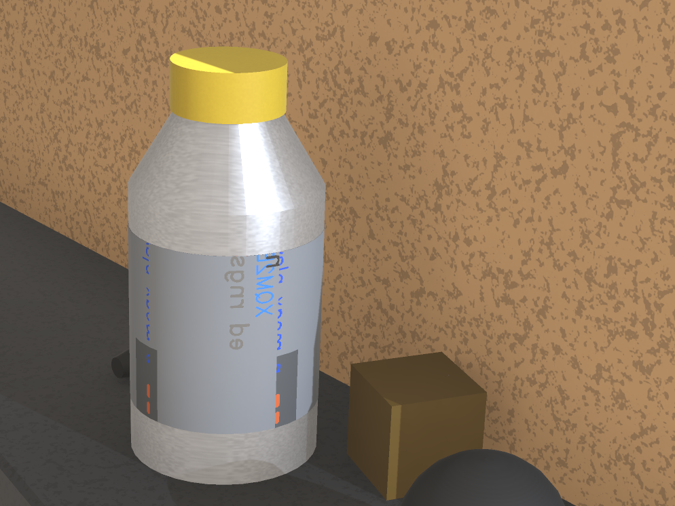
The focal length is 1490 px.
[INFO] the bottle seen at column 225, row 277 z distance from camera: 37.4cm
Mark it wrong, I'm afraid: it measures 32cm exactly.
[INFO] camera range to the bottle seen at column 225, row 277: 32cm
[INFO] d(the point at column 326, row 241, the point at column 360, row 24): 5.9cm
